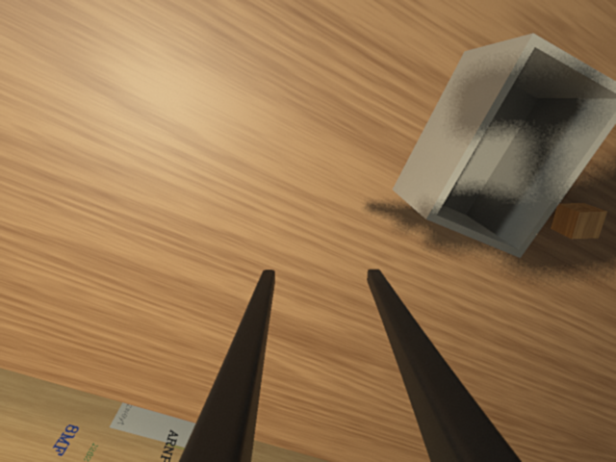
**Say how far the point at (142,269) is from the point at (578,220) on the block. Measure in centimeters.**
44.7

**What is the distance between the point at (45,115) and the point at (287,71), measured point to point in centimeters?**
21.6

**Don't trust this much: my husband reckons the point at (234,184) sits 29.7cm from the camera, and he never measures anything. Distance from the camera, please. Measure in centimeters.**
32.6

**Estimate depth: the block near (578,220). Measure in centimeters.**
33.1

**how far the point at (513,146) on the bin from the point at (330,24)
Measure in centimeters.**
20.3

